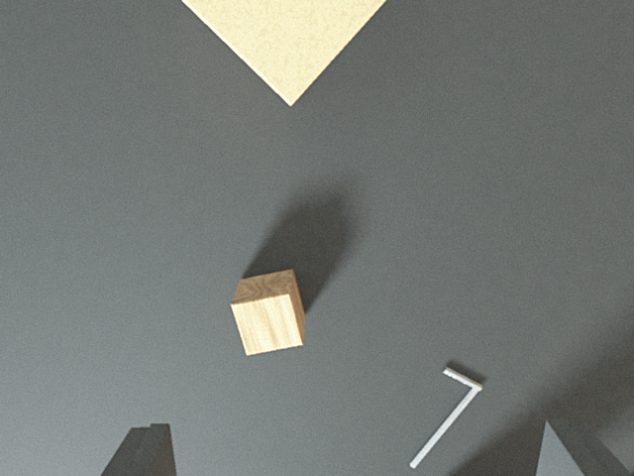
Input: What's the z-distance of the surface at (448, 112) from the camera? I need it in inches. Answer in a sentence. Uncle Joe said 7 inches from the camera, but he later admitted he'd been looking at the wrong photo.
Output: Along the camera's viewing axis, the surface at (448, 112) is 8.3 inches out.
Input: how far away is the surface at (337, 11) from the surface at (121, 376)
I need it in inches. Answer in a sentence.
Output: The 3D distance between the surface at (121, 376) and the surface at (337, 11) comes to 8.6 inches.
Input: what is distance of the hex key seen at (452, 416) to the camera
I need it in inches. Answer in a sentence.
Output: Relative to the camera, the hex key seen at (452, 416) sits at a depth of 10.4 inches.
